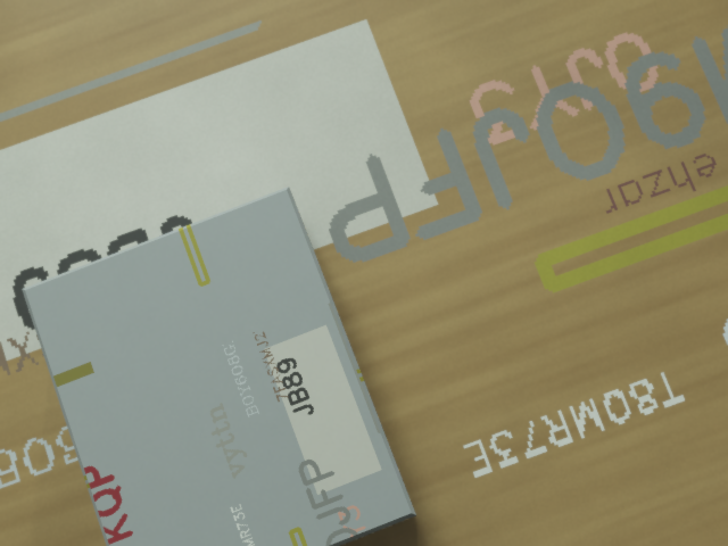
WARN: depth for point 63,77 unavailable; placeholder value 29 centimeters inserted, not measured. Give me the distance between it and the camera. 32.6 centimeters
